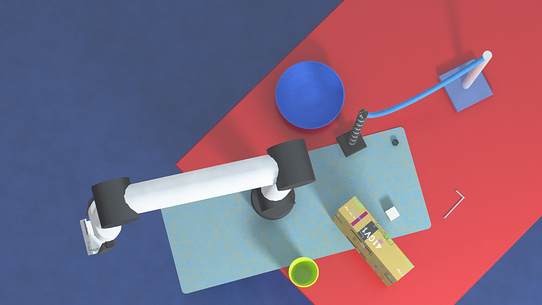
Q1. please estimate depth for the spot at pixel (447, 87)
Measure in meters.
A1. Somewhere near 3.84 m.

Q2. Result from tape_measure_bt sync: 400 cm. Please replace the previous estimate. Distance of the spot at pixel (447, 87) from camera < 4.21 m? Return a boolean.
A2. True

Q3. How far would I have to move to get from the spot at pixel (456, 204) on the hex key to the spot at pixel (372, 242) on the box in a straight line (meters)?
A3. I get 0.4 m.

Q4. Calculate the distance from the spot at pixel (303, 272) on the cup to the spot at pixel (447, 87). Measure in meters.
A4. I get 0.63 m.

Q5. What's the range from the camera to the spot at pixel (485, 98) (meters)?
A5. That's 4 m.

